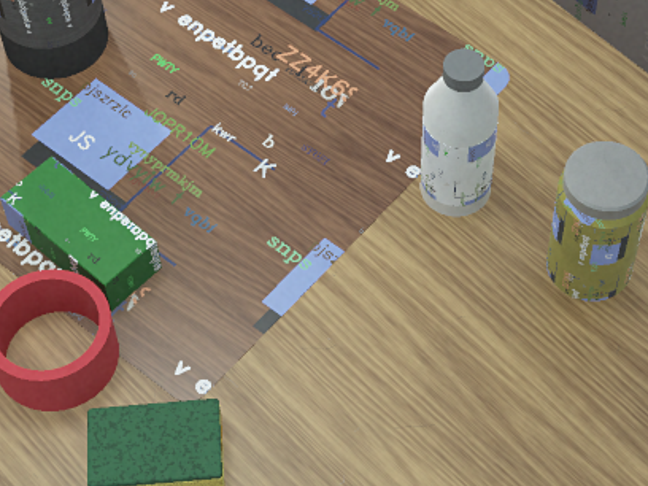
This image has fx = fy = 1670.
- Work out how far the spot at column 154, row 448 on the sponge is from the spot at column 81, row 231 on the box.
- approx. 18.6 cm
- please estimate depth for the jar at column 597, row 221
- approx. 117.8 cm
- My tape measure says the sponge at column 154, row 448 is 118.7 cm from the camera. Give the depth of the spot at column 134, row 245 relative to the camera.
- approx. 126.2 cm
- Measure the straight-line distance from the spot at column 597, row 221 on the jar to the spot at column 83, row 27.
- approx. 46 cm
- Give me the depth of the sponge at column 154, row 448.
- 118.7 cm
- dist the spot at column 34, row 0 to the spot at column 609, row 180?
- approx. 47.3 cm
